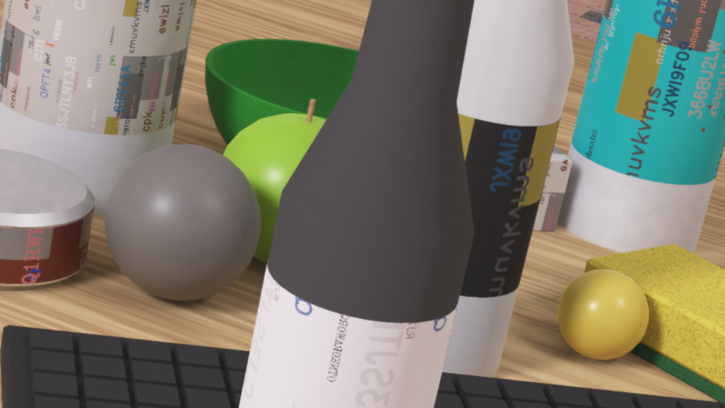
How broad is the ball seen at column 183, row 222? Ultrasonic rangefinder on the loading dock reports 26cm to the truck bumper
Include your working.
Depth ≈ 87.1 cm
Edges: (109, 246), (256, 197)
Apparent size = √((256 − 109)² + (246 − 197)²) = 155 px
Focal length ≈ 2080 px
True size = depth × apparent size / focal length = 87.1 × 155 / 2080 = 6.5 cm
